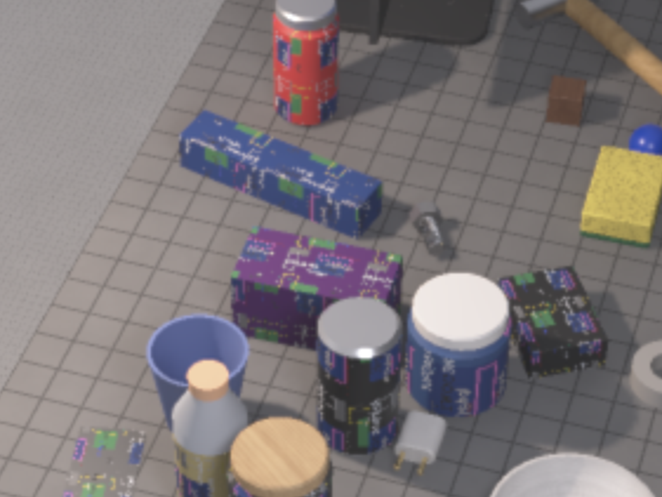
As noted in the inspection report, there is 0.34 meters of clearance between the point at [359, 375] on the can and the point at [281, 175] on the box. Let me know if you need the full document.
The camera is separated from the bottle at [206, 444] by 1.79 meters.
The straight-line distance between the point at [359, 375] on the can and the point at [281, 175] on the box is 0.34 meters.
